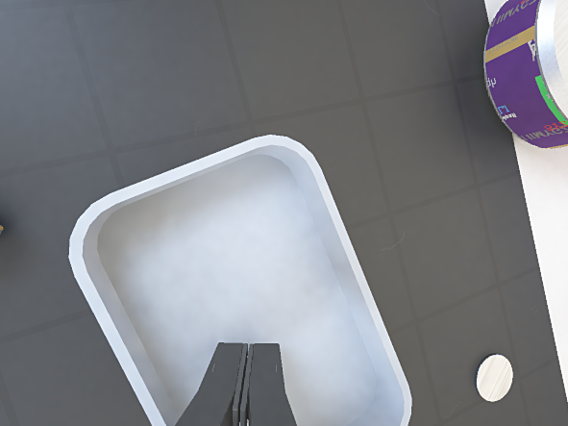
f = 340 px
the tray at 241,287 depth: 5.4 inches
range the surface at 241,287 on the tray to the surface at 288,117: 2.9 inches
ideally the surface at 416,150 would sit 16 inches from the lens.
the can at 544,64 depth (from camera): 5.8 inches
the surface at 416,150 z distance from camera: 6.5 inches
